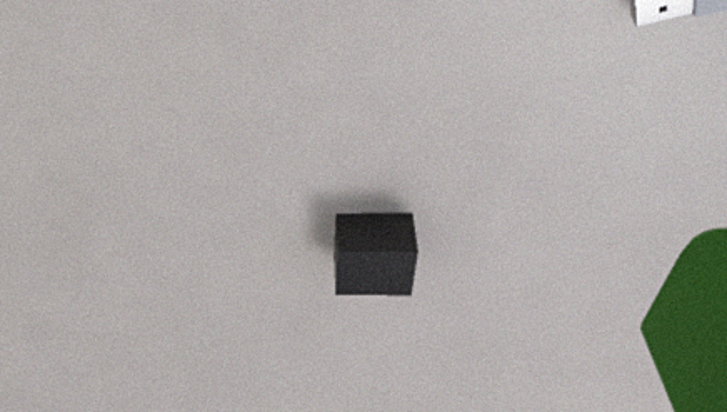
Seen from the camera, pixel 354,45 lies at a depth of 20.5 cm.
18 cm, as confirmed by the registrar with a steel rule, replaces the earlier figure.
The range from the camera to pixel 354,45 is 18 cm.
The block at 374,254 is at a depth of 21 cm.
